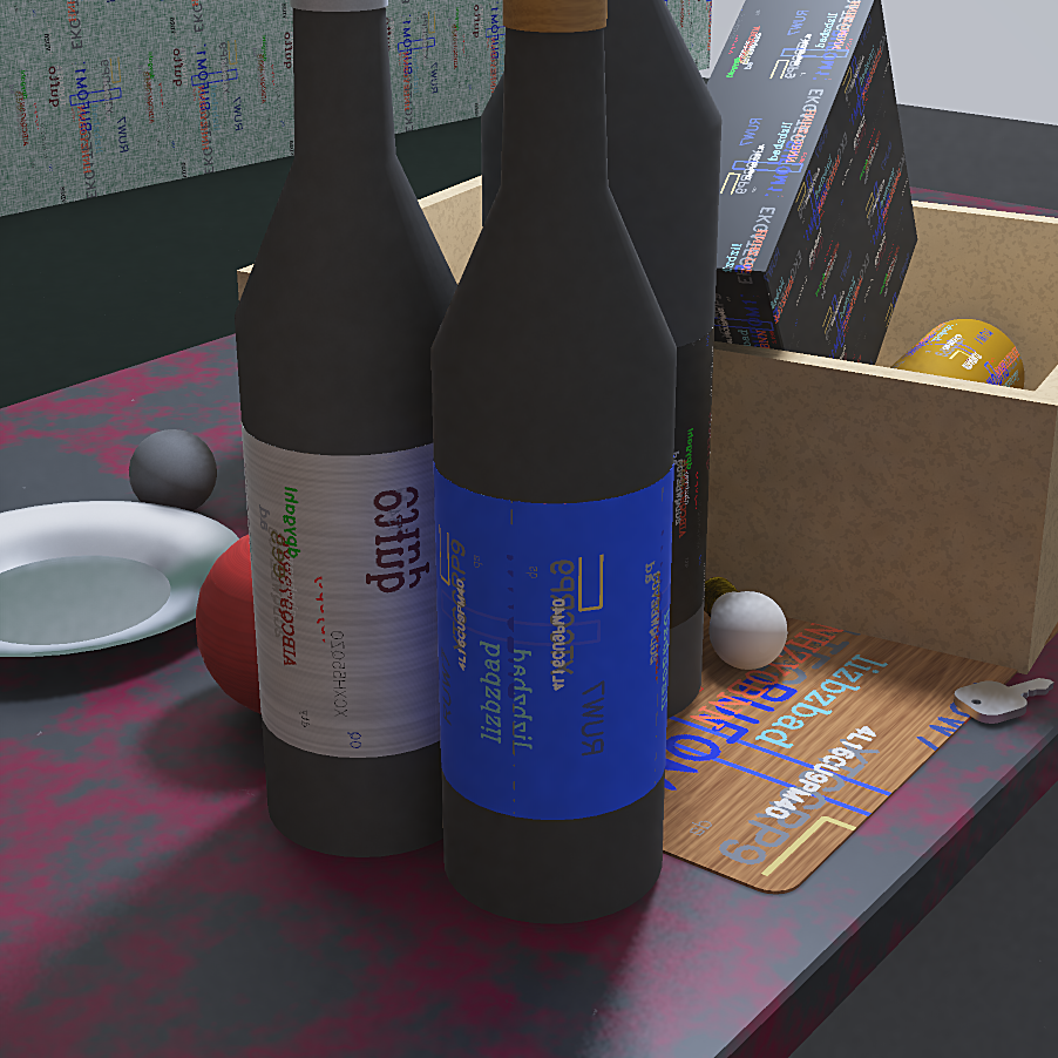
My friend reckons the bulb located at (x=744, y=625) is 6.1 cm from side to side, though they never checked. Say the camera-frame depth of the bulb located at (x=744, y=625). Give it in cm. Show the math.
Actual size: about 3.1 cm
Opposite edges: (710, 623), (786, 623)
Apparent size = 786 - 710 = 76 px
Focal length: about 1810 px
Depth = focal length * actual size / apparent size = 1810 * 3.1 / 76 = 73.8 cm
